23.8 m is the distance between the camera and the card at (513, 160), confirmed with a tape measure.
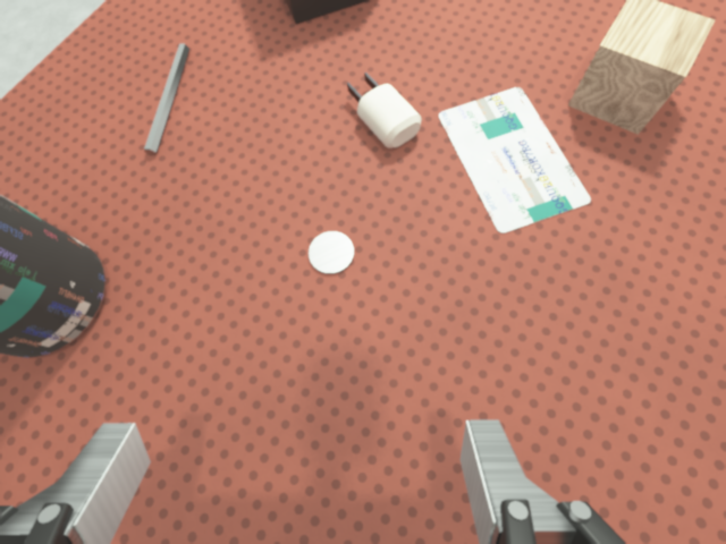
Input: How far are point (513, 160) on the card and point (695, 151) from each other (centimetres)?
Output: 10 centimetres
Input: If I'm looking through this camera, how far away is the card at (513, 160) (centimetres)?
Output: 23.8 m can't be right. It looks like about 23.8 centimetres.
